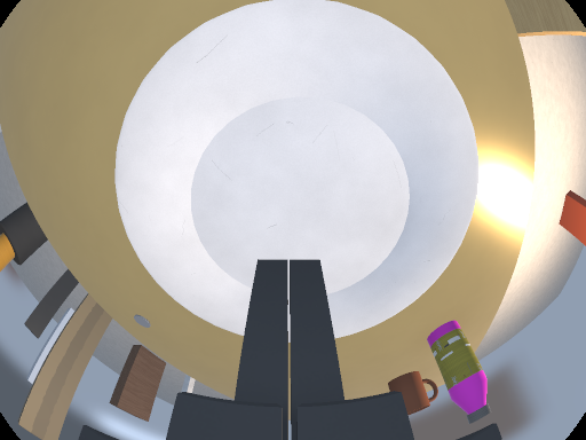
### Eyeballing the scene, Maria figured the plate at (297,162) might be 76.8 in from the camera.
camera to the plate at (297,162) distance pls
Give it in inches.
About 4.7 in from the camera.

